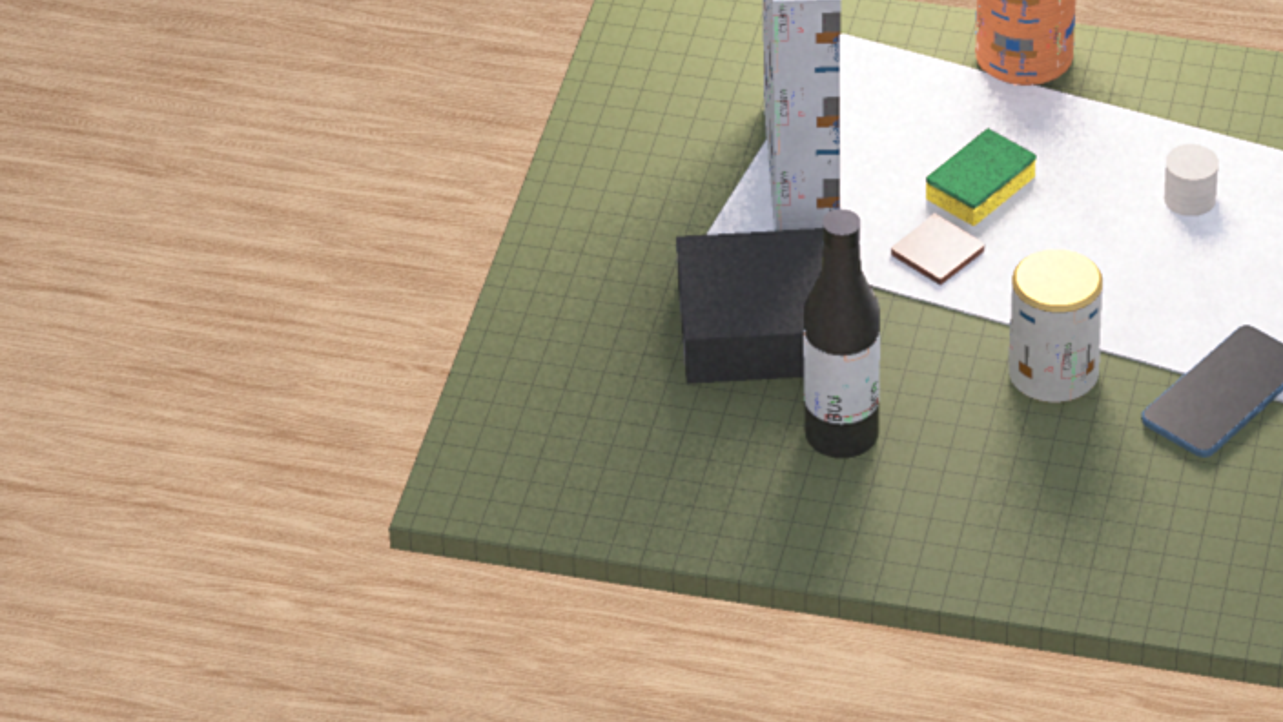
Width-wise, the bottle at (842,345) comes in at 0.06 m.
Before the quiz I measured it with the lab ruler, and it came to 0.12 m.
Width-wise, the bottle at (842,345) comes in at 0.12 m.
